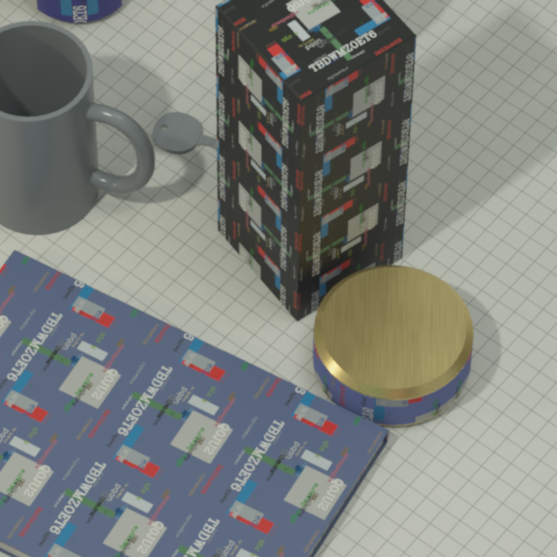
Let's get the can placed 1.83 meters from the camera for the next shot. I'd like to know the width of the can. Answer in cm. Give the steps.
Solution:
Distance from the camera ≈ 189.3 cm
Edges: (313, 345), (472, 345)
Apparent size = 472 - 313 = 159 px
Focal length ≈ 3580 px
Physical size = distance from the camera × apparent size / focal length = 189.3 × 159 / 3580 = 8.4 cm
